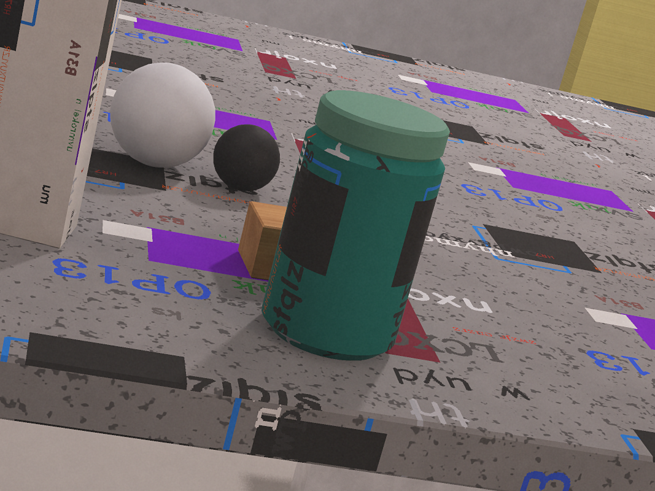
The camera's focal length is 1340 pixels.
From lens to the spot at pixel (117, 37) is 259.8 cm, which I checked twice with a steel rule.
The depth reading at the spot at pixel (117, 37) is 259.8 cm.
